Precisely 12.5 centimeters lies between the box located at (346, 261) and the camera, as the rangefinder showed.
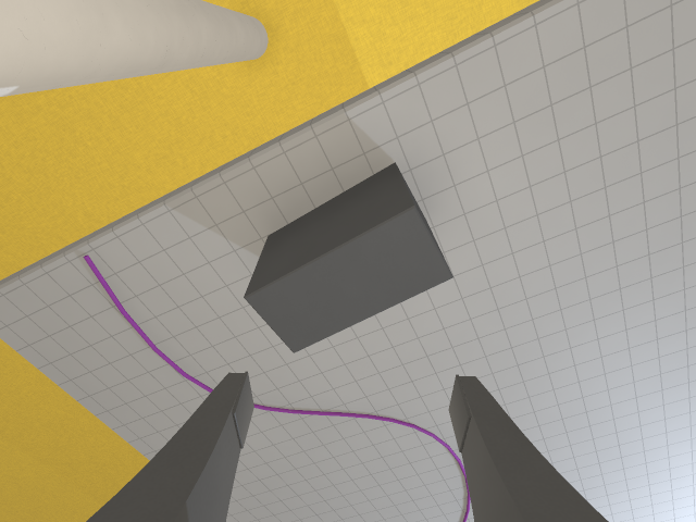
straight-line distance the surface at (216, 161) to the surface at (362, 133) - 67.9 centimeters
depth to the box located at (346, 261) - 12.5 centimeters
